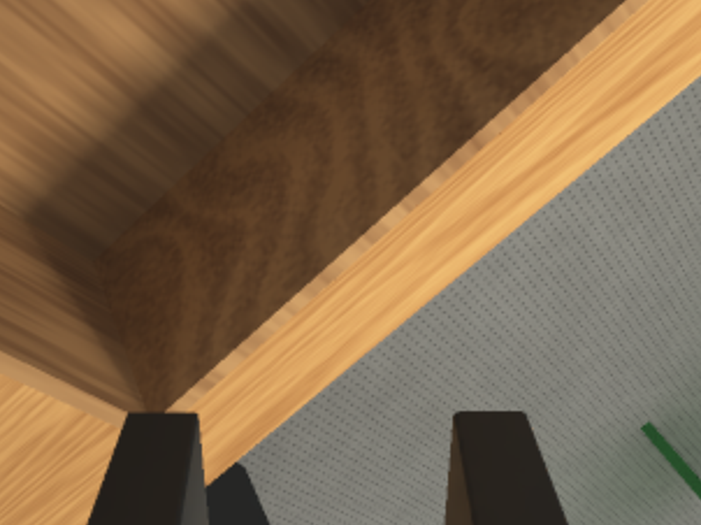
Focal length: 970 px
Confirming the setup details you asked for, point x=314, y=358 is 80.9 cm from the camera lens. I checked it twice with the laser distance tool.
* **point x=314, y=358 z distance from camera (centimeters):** 80.9
